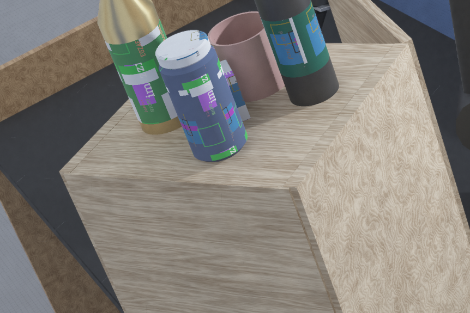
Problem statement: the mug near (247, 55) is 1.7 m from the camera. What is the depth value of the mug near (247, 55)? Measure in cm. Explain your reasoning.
Depth ~ 170.0 cm (from the question)
So the depth is 170.0 cm.
